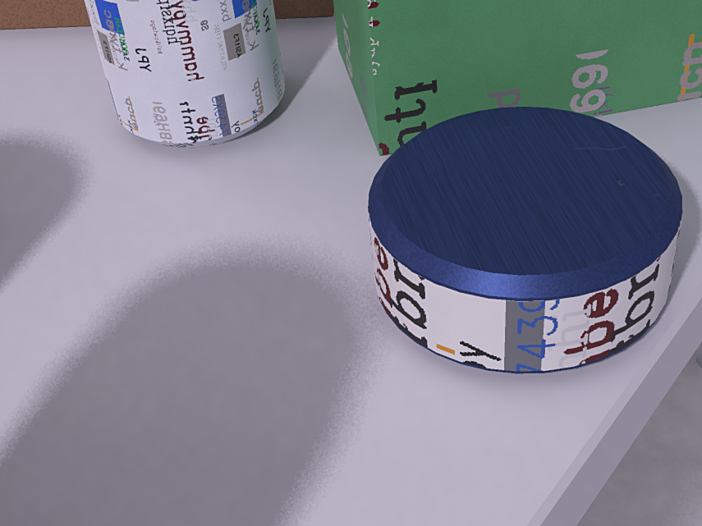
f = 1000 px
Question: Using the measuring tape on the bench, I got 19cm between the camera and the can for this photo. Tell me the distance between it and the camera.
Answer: 19cm

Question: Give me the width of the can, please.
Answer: 5.9cm

